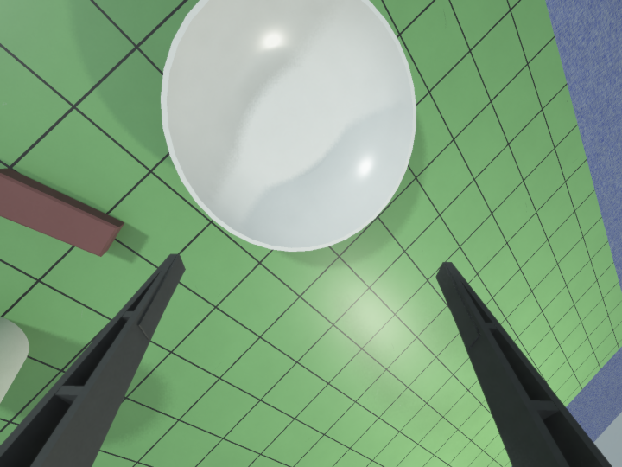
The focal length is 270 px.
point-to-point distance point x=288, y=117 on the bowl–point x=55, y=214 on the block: 6.8 inches
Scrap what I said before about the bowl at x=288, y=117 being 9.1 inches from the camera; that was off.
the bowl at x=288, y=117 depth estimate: 8.5 inches
